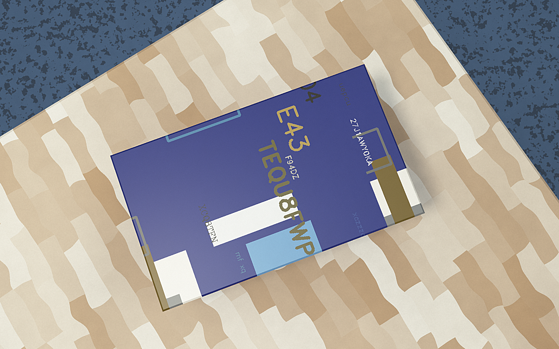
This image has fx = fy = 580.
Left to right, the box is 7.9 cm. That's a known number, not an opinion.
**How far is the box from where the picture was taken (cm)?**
28

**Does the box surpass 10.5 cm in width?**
no

